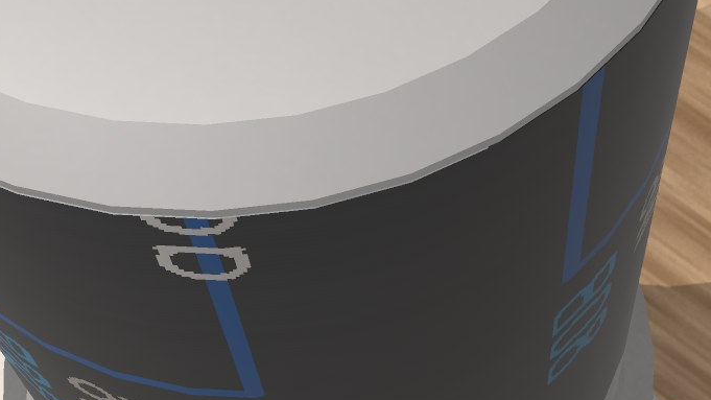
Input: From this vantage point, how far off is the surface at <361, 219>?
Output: 4.4 in
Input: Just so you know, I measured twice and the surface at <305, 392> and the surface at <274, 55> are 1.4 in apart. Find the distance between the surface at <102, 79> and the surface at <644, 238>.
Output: 2.6 in
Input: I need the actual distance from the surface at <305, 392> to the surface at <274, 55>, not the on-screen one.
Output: 1.4 in
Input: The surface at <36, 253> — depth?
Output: 4.3 in
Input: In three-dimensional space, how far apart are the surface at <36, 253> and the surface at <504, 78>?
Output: 1.3 in
